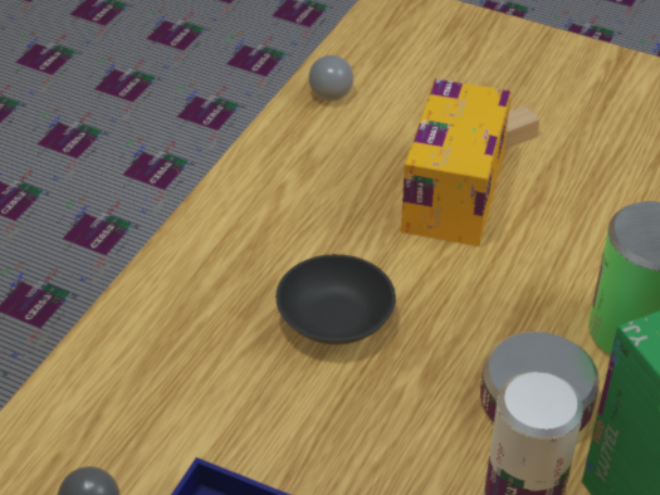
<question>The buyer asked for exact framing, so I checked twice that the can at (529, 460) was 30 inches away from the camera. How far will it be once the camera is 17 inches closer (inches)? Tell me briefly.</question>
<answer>That comes to 13 inches.</answer>
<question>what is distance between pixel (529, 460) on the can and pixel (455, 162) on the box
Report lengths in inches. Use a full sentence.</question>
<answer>A string stretched from pixel (529, 460) on the can to pixel (455, 162) on the box would measure 11.5 inches.</answer>
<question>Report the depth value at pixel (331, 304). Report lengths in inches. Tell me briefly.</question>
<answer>The depth at pixel (331, 304) is 38.4 inches.</answer>
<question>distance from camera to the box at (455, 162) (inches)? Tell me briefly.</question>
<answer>The depth at the box at (455, 162) is 38.9 inches.</answer>
